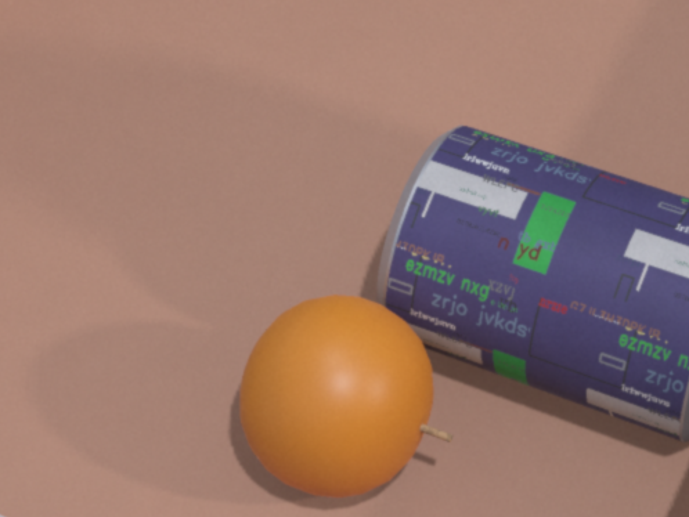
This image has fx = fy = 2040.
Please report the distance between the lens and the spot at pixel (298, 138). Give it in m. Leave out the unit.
0.757
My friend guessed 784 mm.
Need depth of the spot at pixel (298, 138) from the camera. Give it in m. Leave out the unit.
0.757
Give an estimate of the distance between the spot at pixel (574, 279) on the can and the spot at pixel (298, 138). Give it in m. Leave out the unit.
0.166
